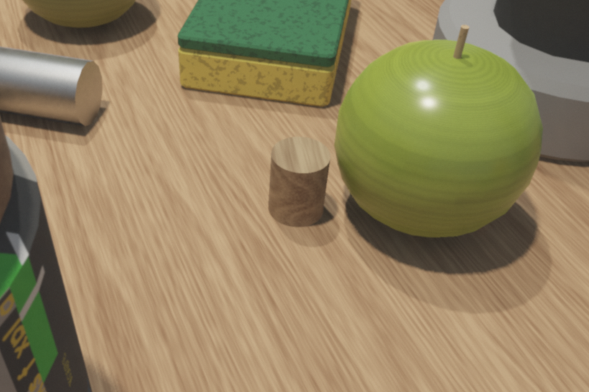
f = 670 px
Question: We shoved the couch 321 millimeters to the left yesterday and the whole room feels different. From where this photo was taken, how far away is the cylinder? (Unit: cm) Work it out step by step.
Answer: Real size ≈ 3.2 cm
Edge pixels: (295, 226), (302, 137)
Size in pixels = √((302 − 295)² + (226 − 137)²) = 89 px
Distance = focal length × real size ÷ size in pixels = 670 × 3.2 ÷ 89 = 24.1 cm
